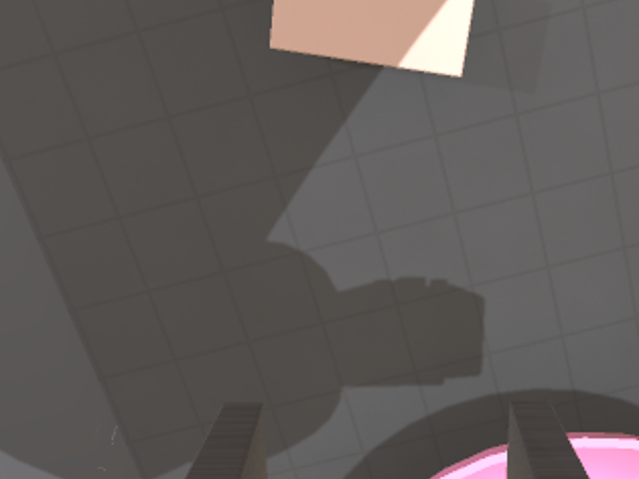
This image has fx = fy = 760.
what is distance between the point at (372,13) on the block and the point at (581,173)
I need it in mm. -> 80 mm
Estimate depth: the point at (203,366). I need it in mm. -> 255 mm
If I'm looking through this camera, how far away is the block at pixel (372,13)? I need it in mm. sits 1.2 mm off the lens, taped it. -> About 205 mm, going by the photo. Is 1.2 mm a typo?
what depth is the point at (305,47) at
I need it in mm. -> 209 mm
